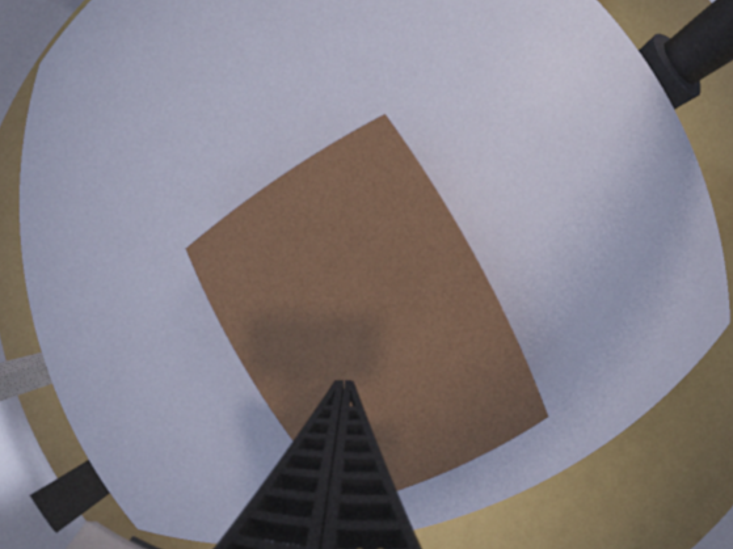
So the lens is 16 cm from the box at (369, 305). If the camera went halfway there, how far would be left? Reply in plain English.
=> That would be 8 cm.
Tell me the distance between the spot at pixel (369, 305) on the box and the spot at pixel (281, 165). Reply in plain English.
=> Going straight from the spot at pixel (369, 305) on the box to the spot at pixel (281, 165) covers 12.8 cm.
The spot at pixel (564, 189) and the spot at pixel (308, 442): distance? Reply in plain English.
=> The spot at pixel (564, 189) and the spot at pixel (308, 442) are 23 cm apart.
